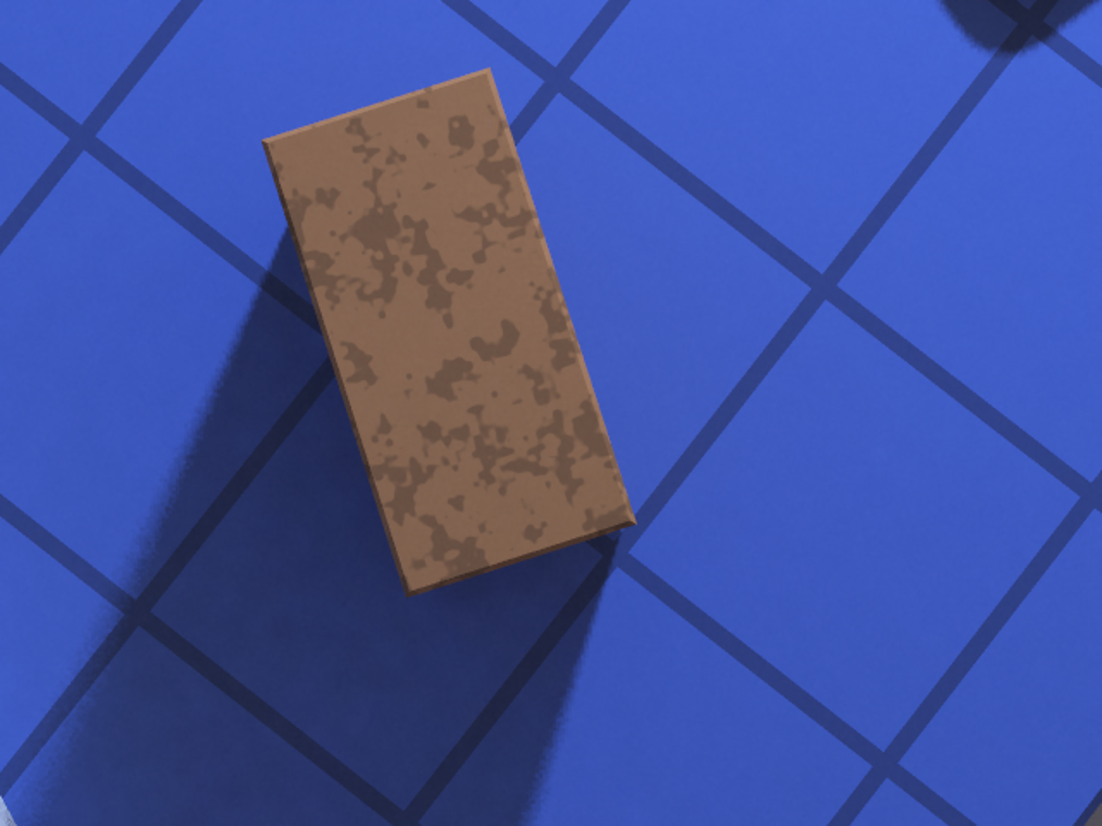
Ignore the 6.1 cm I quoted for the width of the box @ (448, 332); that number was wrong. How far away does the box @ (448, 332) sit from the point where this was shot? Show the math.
Physical size ≈ 3.4 cm
Endpoints: (334, 368), (562, 295)
Apparent size = √((562 - 334)² + (368 - 295)²) = 239 px
Focal length ≈ 2370 px
Distance from the camera = focal length × physical size / apparent size = 2370 × 3.4 / 239 = 33.7 cm
